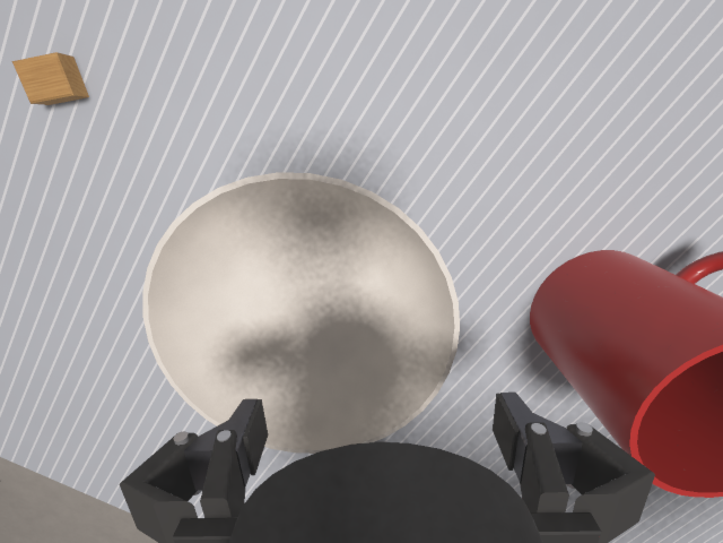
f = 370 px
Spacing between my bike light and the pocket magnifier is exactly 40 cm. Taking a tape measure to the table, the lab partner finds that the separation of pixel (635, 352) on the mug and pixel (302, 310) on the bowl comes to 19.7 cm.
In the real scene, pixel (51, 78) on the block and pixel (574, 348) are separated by 33.5 cm, point to point.
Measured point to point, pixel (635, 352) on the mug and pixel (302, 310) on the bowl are 19.7 cm apart.
